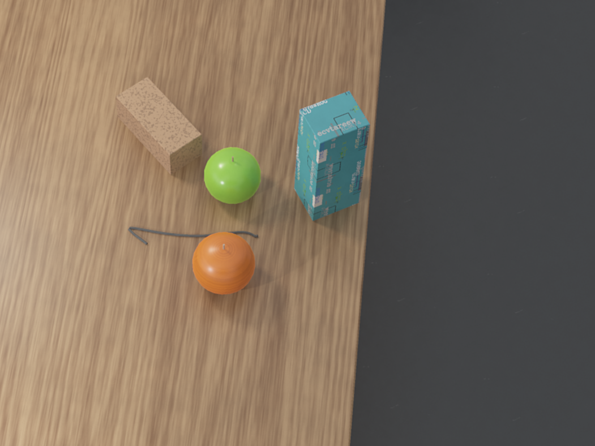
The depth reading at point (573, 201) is 3.08 m.
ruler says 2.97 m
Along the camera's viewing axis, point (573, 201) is 2.97 m out.
